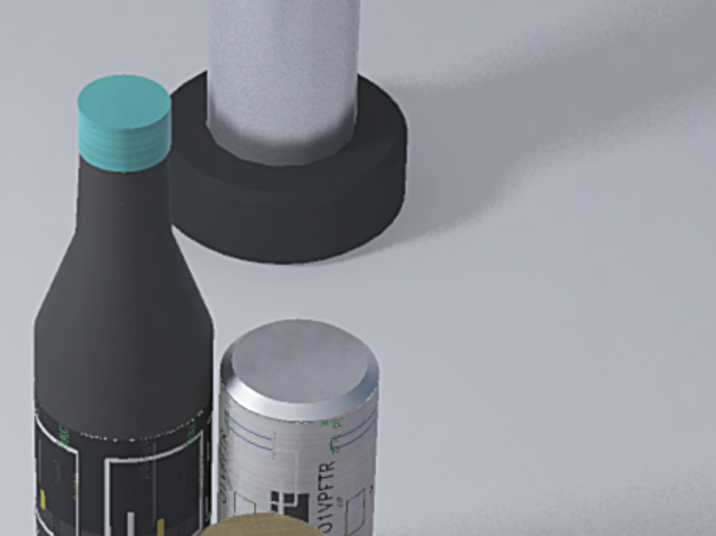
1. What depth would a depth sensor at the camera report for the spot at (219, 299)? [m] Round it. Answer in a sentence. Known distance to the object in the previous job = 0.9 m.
The spot at (219, 299) has a depth from the camera of 1.9 m.
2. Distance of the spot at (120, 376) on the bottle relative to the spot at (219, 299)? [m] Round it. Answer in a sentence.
From the spot at (120, 376) on the bottle to the spot at (219, 299) it is 0.3 m.
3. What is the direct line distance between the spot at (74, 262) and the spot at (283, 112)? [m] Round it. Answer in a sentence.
As the crow flies, the spot at (74, 262) to the spot at (283, 112) is 0.3 m.
